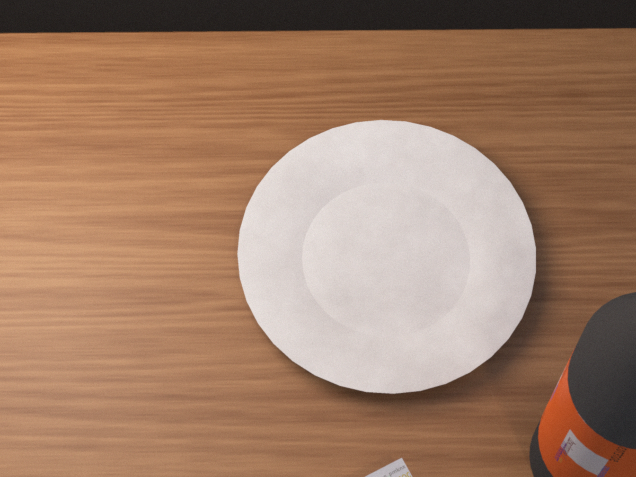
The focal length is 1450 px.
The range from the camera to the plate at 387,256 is 97.4 centimetres.
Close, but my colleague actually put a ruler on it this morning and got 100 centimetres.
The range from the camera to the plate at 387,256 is 100 centimetres.
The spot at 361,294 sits 98.8 centimetres from the camera.
